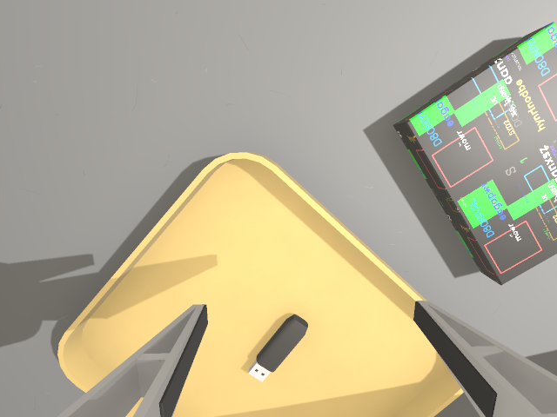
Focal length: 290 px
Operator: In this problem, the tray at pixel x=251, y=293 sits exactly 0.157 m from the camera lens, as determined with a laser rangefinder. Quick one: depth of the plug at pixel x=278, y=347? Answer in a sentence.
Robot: It's 0.154 m away.
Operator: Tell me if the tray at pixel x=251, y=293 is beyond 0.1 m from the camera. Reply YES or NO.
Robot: YES.
